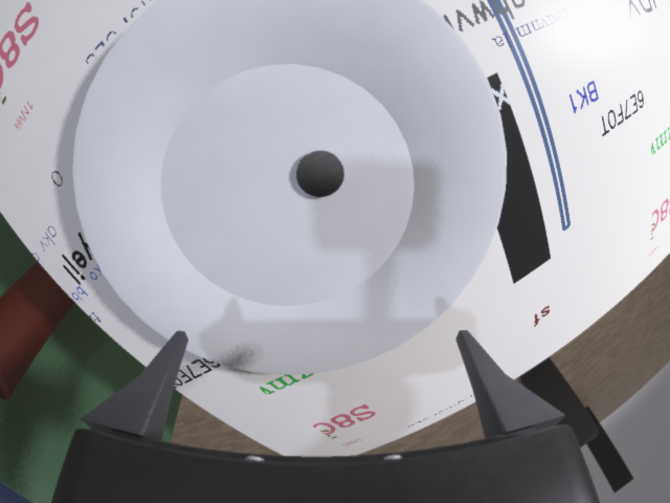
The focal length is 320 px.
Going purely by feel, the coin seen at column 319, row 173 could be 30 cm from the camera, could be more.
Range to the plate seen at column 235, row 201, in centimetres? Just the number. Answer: 15
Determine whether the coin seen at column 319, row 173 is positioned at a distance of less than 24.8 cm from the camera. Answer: Yes.
